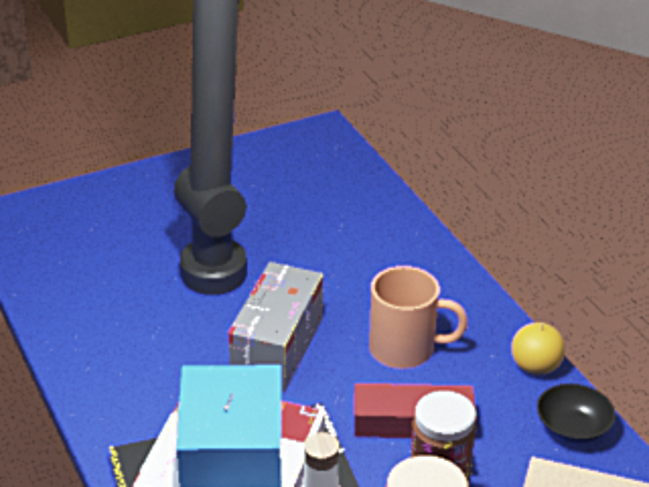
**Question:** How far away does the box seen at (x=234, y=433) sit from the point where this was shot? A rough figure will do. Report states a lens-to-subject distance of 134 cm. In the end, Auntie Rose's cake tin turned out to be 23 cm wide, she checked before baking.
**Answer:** 134 cm

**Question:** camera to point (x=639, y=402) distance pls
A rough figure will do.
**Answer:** 270 cm

